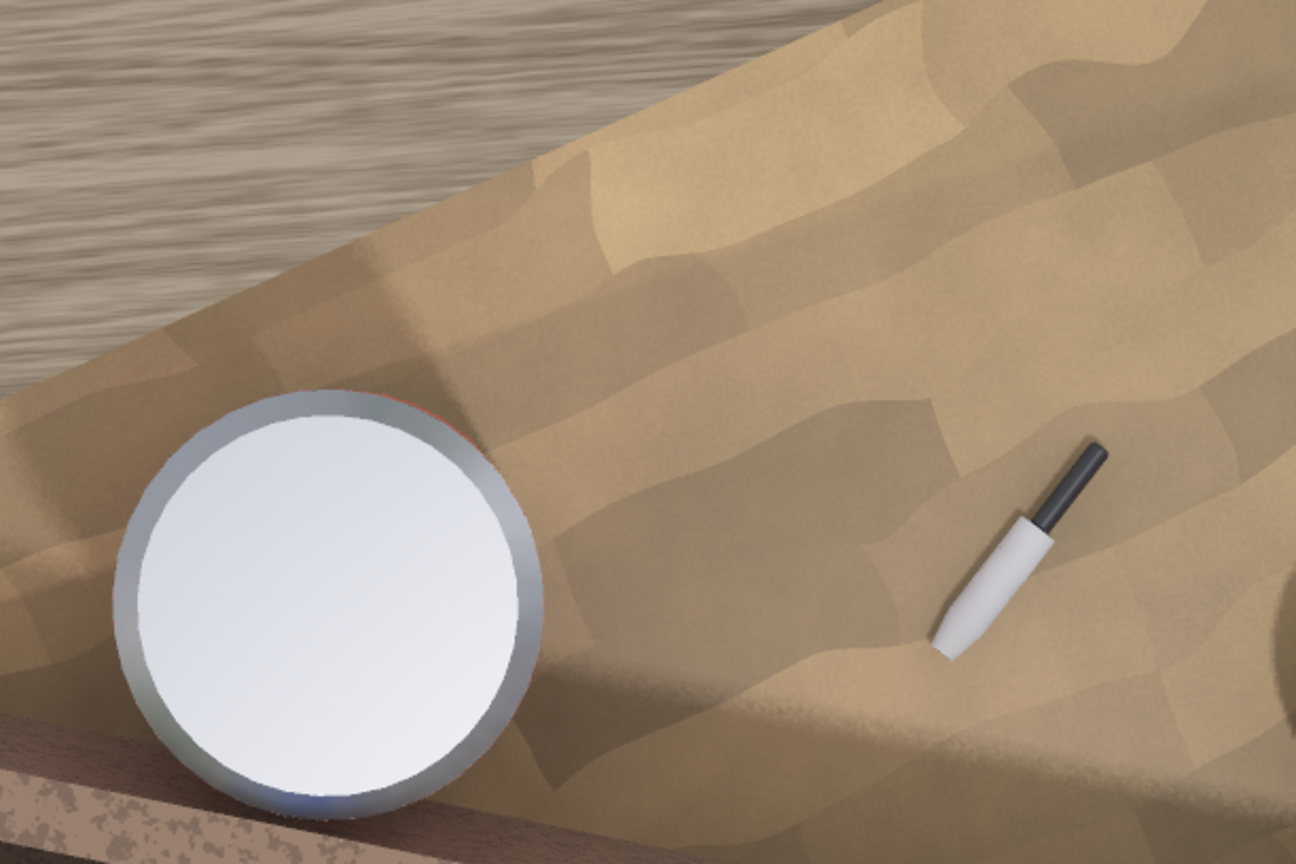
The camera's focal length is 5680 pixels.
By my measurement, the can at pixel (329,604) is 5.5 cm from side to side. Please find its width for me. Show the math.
Real size ≈ 5.5 cm, as given
Answer: 5.5 cm
